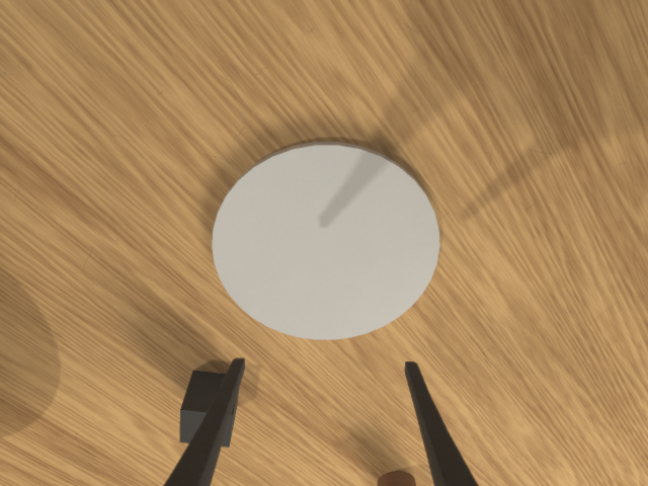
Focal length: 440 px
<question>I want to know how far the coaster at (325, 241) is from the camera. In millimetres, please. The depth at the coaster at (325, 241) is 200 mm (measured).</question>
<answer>200</answer>
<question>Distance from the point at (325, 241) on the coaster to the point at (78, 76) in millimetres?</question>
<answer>119</answer>
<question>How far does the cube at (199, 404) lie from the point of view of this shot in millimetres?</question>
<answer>229</answer>
